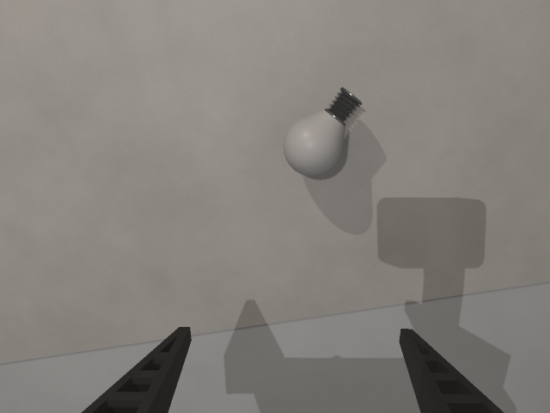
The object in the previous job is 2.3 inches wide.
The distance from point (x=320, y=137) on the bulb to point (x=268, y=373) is 6.8 inches.
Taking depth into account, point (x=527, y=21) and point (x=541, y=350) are 8.4 inches apart.
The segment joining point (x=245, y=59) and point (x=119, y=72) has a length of 2.6 inches.
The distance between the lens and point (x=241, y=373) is 10.3 inches.
